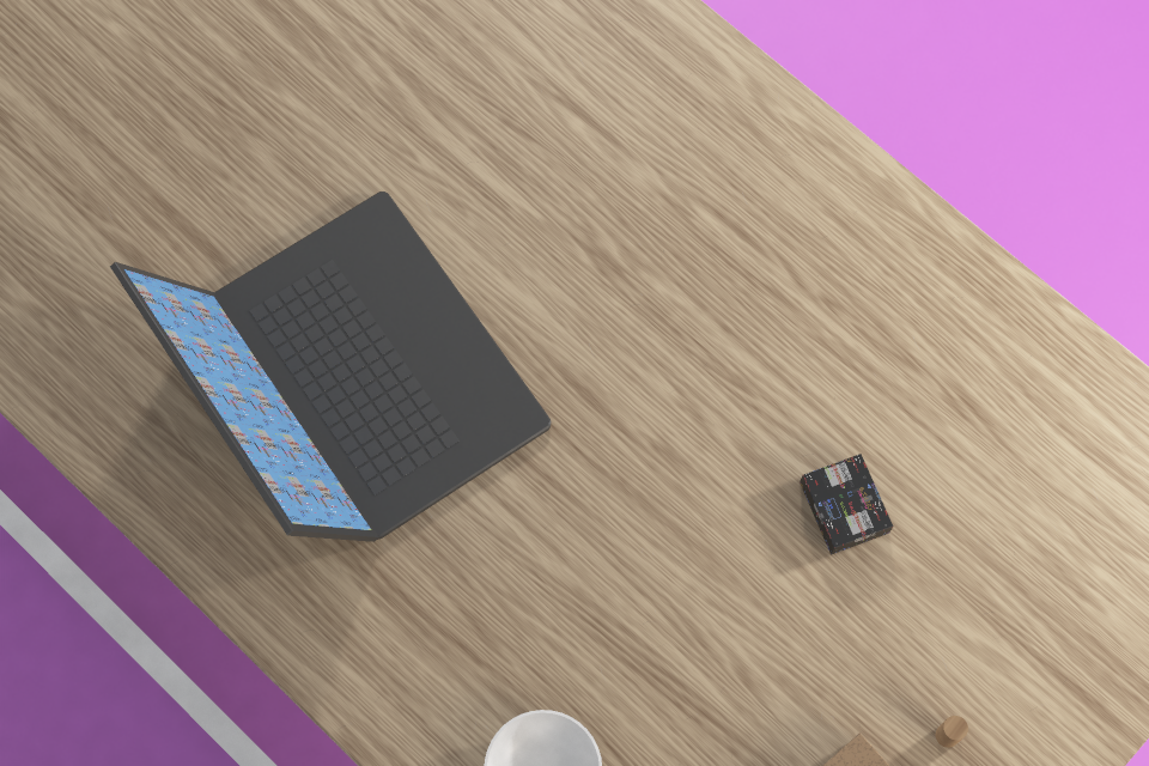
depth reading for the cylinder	207 cm
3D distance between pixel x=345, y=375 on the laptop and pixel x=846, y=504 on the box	57 cm
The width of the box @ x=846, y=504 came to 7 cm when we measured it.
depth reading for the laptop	214 cm
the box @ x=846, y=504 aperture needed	7 cm
